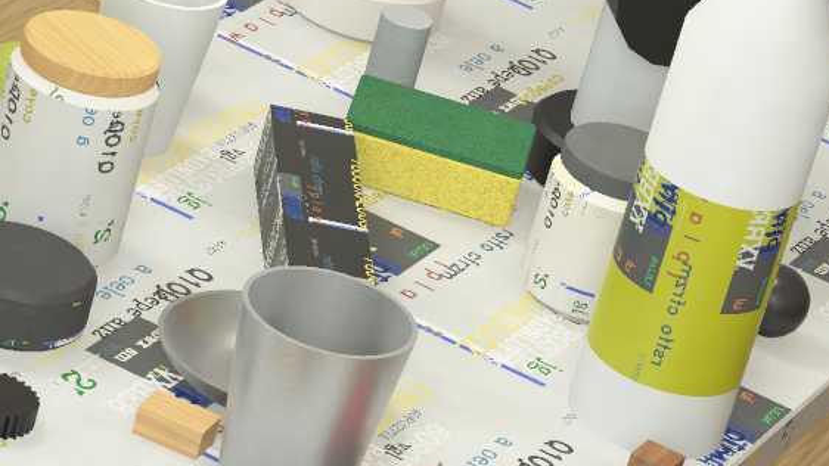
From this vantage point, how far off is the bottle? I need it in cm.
268
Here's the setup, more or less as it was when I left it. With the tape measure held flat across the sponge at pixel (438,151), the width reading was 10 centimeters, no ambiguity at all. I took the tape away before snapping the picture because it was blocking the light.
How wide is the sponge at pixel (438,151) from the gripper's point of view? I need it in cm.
10
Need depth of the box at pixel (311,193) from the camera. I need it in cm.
281
